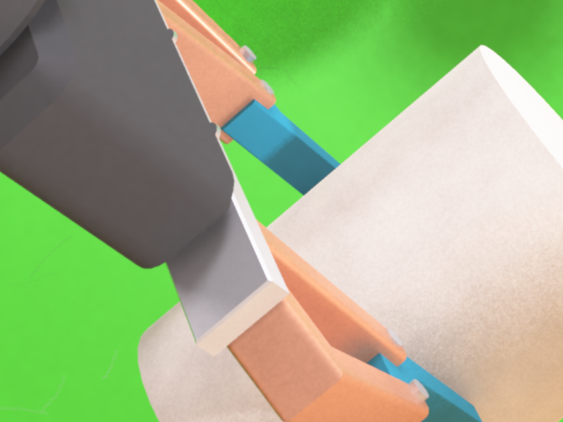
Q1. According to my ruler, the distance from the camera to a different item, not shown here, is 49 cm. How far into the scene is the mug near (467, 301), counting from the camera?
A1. Approximately 37 cm.

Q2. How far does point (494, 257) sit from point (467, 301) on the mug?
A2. Somewhere around 1 cm.

